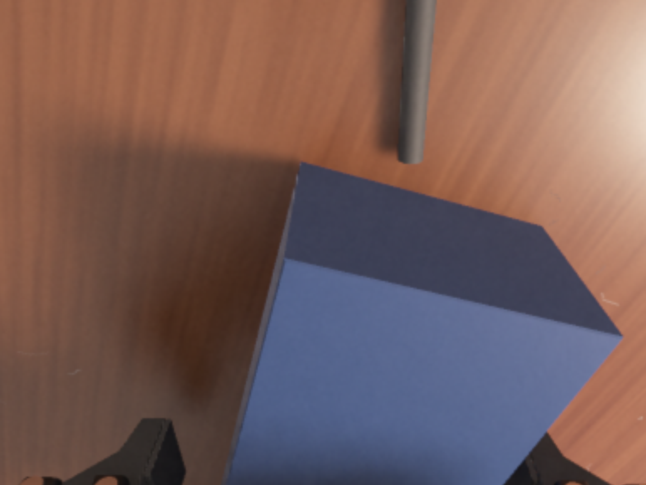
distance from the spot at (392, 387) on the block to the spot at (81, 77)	0.073 meters
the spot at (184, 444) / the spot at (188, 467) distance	0.011 meters
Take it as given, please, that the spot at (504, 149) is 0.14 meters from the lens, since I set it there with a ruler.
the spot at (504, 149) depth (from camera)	0.14 meters
